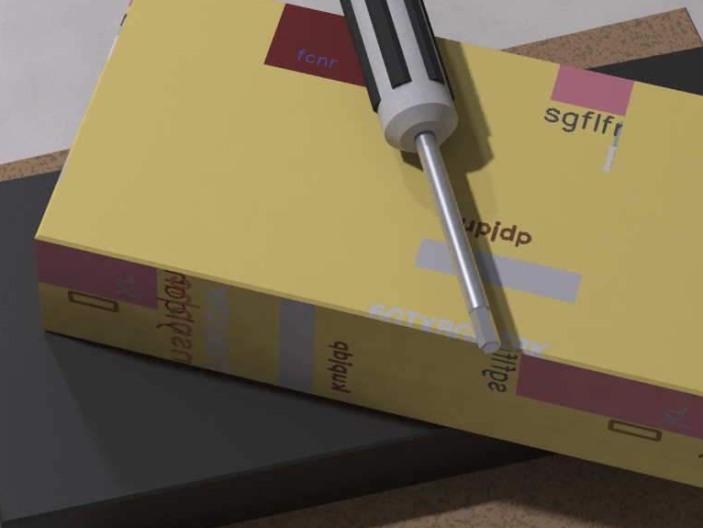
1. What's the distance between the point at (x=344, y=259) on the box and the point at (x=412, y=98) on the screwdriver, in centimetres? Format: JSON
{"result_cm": 4.1}
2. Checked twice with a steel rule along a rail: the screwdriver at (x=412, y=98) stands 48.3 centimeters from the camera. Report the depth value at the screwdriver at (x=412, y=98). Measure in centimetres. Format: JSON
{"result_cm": 48.3}
